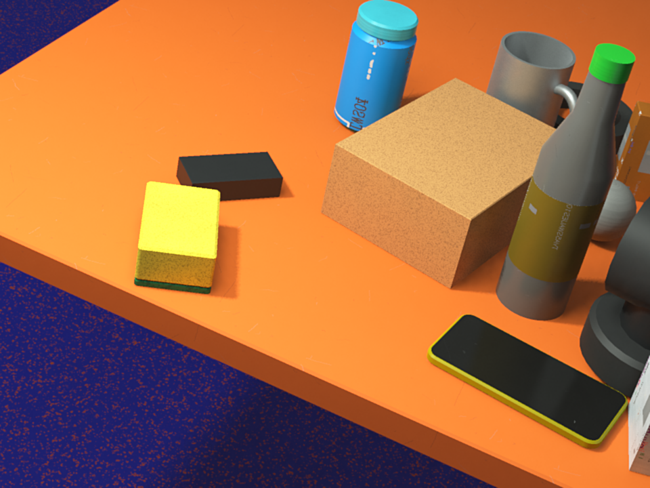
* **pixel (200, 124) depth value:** 122.7 cm
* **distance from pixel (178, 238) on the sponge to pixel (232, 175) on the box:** 13 cm
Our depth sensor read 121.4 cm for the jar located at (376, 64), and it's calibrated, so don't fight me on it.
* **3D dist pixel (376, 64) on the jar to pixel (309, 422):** 102.3 cm
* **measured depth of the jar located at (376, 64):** 121.4 cm
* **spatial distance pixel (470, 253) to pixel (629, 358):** 16 cm
